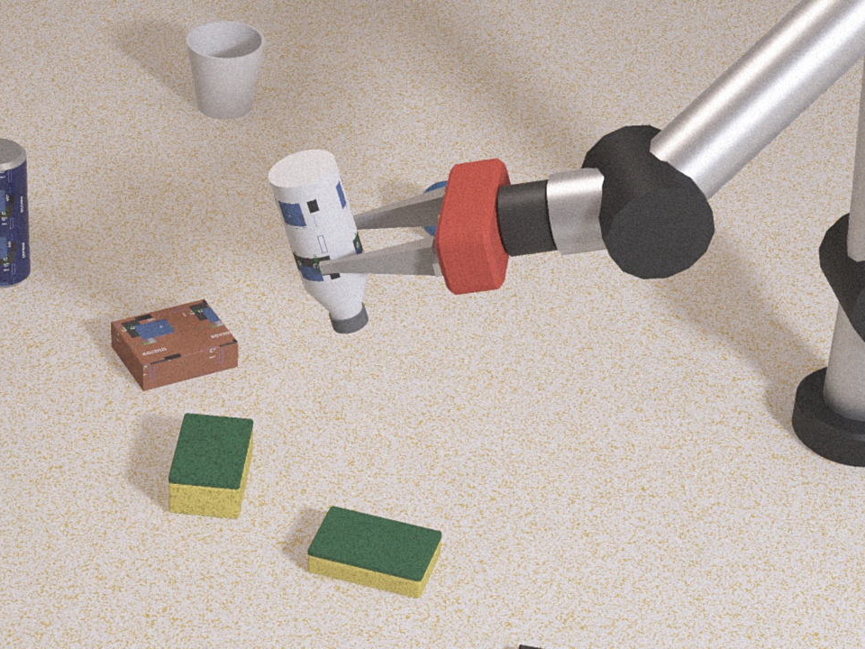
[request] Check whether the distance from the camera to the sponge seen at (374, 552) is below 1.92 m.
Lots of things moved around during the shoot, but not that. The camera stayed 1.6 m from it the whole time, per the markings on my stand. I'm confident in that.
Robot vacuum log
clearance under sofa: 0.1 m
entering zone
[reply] yes
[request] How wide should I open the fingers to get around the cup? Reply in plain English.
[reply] 0.05 m wide.
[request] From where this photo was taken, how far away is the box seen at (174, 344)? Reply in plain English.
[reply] 1.76 m.
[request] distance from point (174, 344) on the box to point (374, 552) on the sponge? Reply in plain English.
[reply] It comes to 0.24 m.
